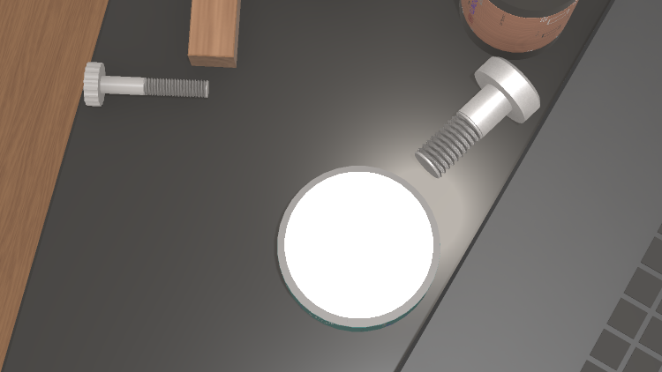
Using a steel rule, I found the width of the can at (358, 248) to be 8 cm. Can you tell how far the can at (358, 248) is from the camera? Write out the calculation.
True span ≈ 8.0 cm (your figure)
Edges: (277, 248), (440, 248)
Span in the image = 440 - 277 = 163 px
Focal length ≈ 1400 px
Depth = focal length × true span / span in the image = 1400 × 8.0 / 163 = 68.7 cm
